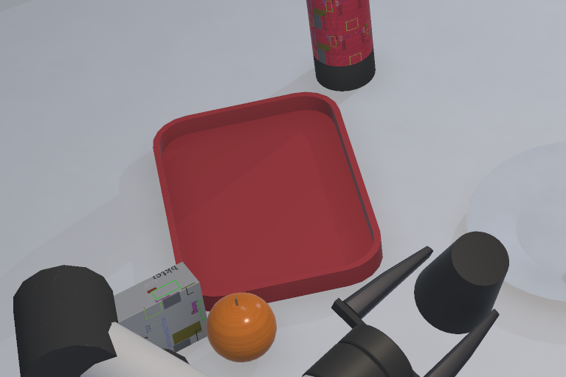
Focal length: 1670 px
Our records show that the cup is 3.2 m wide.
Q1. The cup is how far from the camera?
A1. 1.44 m

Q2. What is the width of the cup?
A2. 3.2 m can't be right. It looks like about 0.07 m.

